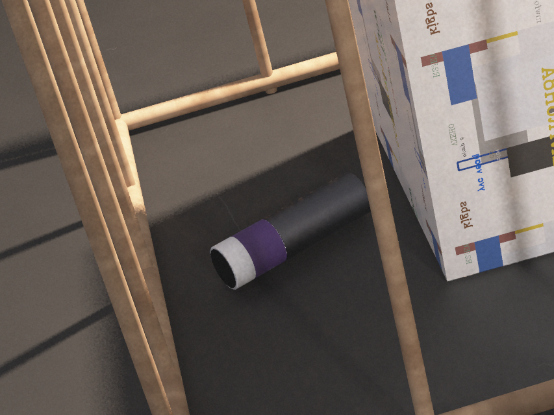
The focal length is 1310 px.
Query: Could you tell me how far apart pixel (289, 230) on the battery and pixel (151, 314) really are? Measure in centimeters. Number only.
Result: 6.2
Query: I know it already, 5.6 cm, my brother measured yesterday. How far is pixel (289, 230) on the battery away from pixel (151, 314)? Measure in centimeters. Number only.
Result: 5.6
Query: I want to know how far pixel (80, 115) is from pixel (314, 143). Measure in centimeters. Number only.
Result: 13.8
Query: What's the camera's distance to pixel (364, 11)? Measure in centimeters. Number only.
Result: 34.8
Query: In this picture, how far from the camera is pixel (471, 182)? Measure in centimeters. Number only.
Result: 31.6
